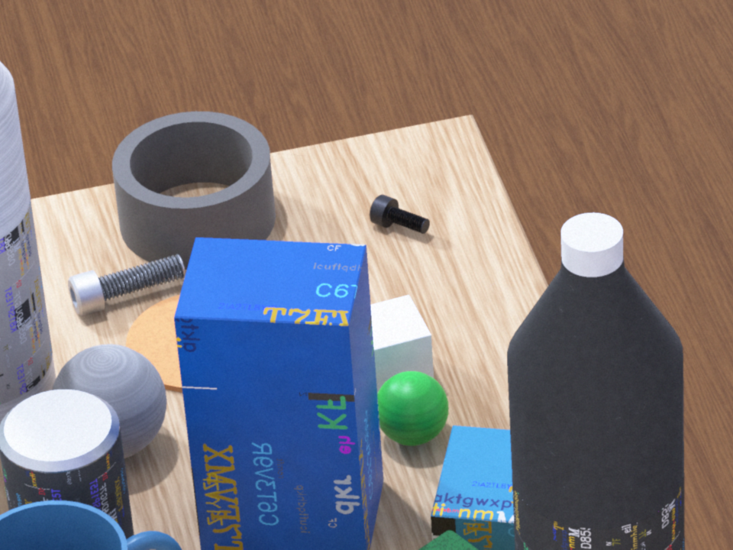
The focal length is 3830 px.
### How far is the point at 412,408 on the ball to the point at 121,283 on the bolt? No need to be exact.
~0.2 m

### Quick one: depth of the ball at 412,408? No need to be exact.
~2.2 m

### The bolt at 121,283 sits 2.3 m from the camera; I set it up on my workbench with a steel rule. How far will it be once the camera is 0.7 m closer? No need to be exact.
1.6 m

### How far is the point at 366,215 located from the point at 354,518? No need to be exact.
~0.3 m

